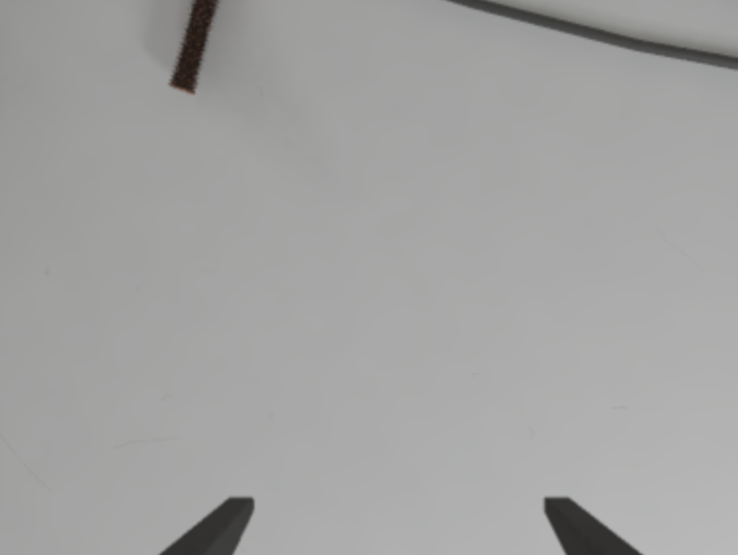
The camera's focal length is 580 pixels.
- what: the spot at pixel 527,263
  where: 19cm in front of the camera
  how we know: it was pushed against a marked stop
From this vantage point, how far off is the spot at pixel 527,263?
It's 19cm away.
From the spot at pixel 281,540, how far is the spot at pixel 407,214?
14.6cm
